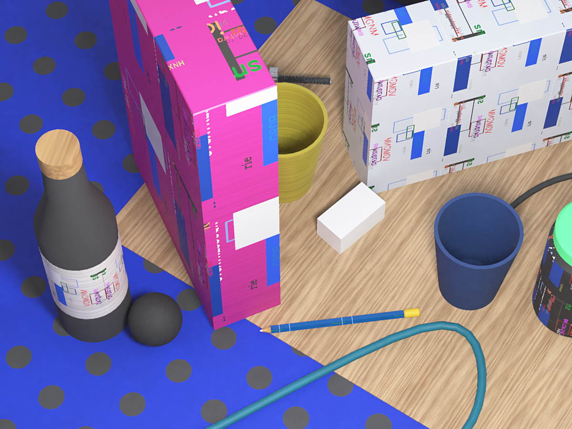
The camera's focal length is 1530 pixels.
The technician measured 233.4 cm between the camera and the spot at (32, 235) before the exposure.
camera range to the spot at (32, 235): 233.4 cm
